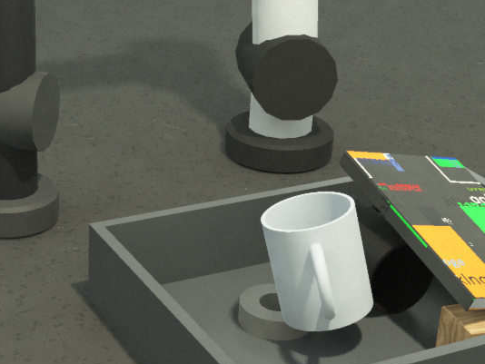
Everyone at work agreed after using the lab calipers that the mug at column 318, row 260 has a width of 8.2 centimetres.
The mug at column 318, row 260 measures 8.2 centimetres across.
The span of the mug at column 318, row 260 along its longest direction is 12.9 centimetres.
